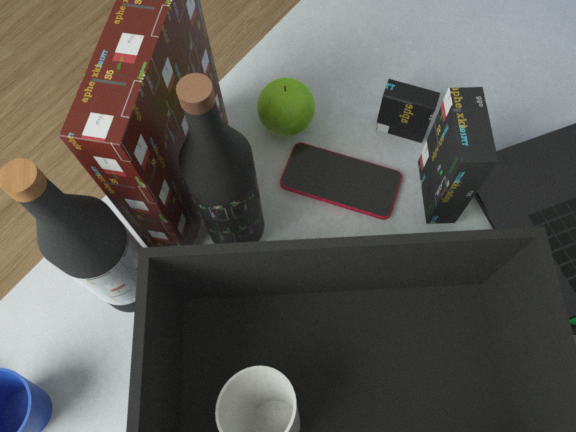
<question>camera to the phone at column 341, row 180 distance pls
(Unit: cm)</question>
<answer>72 cm</answer>
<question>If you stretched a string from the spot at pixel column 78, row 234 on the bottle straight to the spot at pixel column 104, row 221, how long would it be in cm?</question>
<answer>3.2 cm</answer>
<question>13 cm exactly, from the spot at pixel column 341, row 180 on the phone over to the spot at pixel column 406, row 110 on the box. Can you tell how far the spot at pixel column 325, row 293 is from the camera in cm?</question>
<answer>68 cm</answer>
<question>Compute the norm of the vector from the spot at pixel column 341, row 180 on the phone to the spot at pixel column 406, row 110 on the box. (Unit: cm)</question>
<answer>13 cm</answer>
